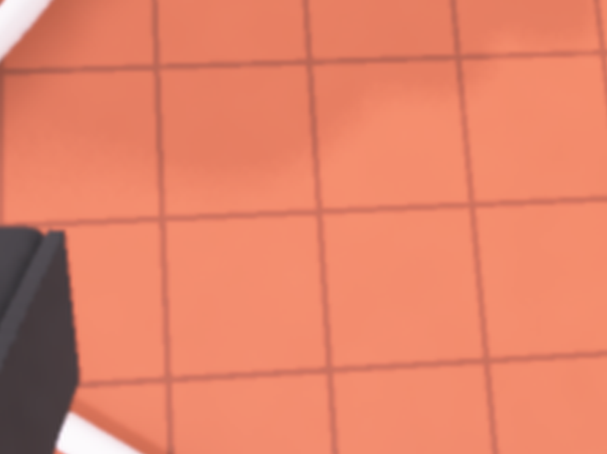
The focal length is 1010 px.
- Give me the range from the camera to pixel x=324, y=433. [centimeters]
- 20.4 centimetres
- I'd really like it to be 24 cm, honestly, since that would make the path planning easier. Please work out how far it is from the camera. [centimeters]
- 20.4 centimetres
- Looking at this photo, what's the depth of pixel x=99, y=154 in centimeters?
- 20.8 centimetres
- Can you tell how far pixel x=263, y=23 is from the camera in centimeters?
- 21.6 centimetres
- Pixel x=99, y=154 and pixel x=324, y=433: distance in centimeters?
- 7.3 centimetres
